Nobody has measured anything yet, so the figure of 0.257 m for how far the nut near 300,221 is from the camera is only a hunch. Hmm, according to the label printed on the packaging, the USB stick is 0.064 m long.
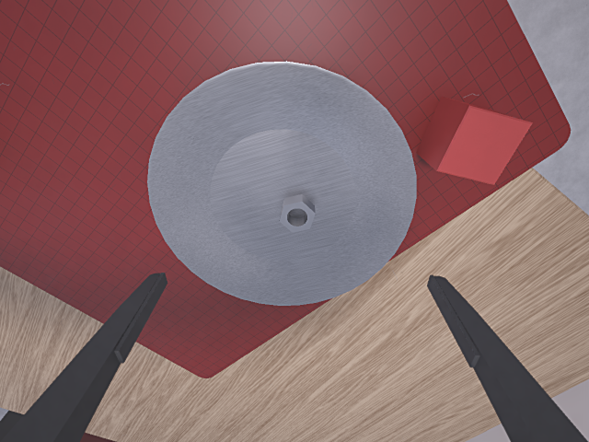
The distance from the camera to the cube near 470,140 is 0.225 m.
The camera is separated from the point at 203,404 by 0.505 m.
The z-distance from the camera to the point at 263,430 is 0.545 m.
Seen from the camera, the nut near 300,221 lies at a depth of 0.308 m.
